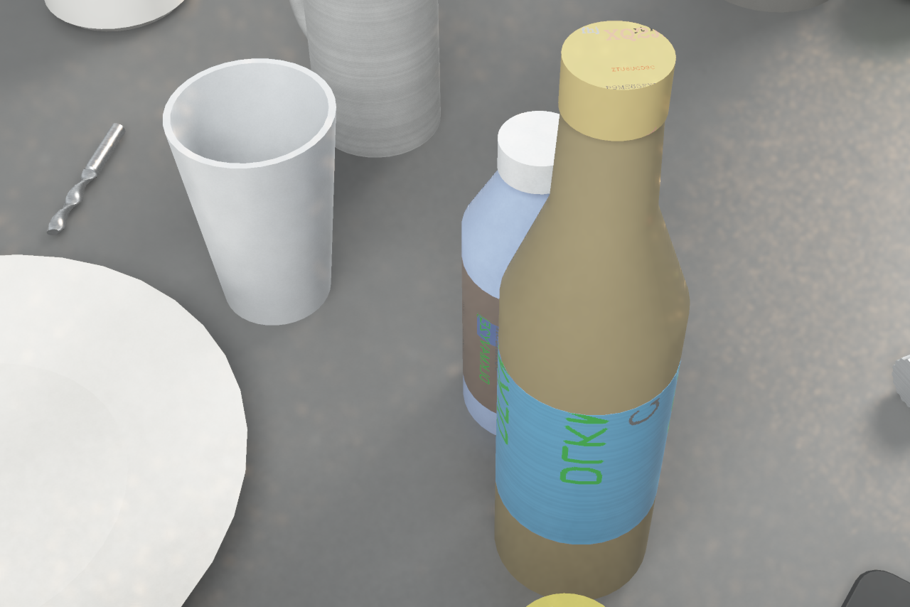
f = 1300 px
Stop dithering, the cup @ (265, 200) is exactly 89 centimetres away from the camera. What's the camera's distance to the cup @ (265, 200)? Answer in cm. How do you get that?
Distance = 89.0 cm, as given
Answer: 89.0 cm
